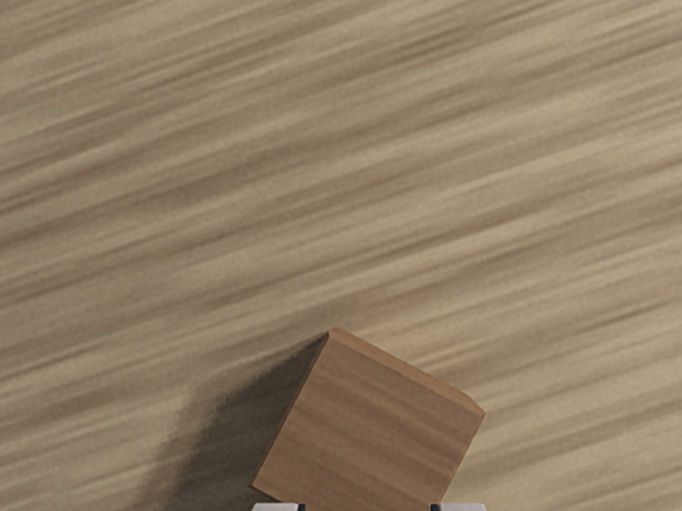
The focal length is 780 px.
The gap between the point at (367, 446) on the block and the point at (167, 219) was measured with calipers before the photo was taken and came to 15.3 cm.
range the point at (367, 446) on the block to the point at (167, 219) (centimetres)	15.3
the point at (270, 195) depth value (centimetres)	37.3
